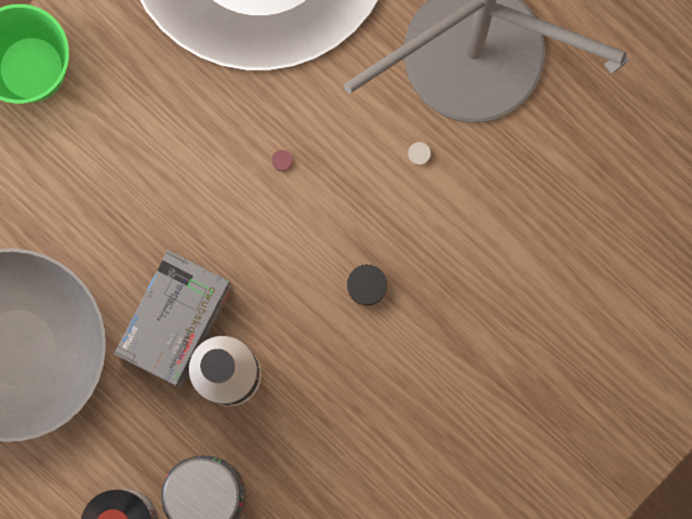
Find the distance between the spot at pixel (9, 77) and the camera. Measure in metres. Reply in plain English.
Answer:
That's 2.9 m.
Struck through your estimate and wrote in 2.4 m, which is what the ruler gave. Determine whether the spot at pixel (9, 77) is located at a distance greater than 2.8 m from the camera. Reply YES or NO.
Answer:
NO
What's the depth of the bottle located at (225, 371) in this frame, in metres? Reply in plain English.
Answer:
Depth: 2.19 m.
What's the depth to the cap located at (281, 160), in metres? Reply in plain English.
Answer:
The depth is 2.39 m.
